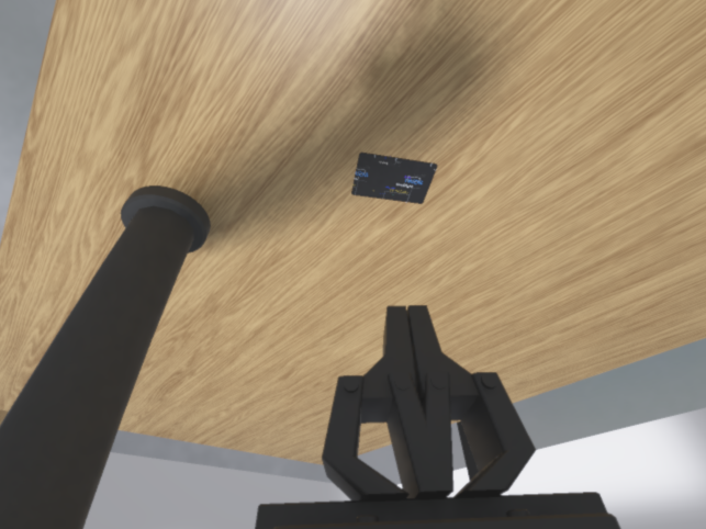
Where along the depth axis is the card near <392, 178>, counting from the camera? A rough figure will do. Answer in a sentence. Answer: The card near <392, 178> sits about 15 inches away.
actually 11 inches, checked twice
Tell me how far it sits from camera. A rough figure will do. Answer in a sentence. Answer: The answer is 11 inches.
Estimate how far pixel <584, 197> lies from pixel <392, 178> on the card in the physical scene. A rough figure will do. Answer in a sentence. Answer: It comes to 7 inches.
